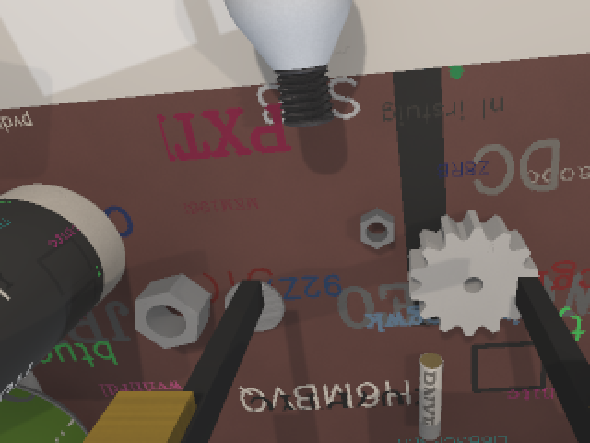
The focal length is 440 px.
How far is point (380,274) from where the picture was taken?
0.18 meters from the camera.
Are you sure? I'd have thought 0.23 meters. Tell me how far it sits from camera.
0.18 meters.
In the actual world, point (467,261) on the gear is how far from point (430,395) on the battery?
Roughly 0.073 meters in a straight line.
